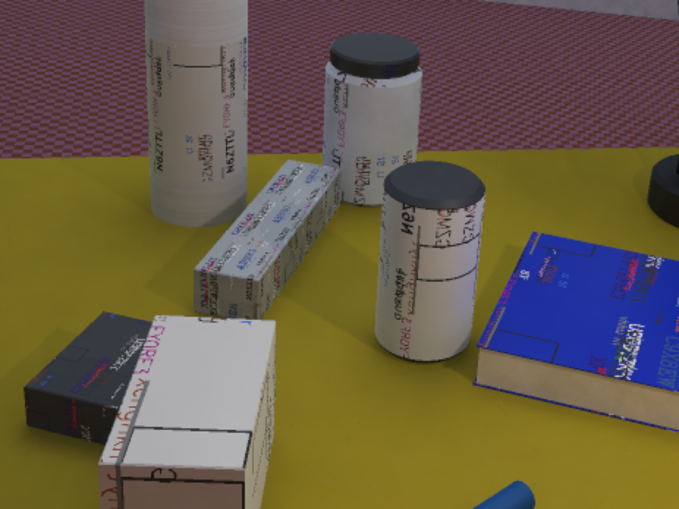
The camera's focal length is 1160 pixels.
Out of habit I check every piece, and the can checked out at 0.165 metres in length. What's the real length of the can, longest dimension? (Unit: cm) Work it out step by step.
Actual size = 16.5 cm (from the question)
There's nothing to calculate: the length is 16.5 cm.
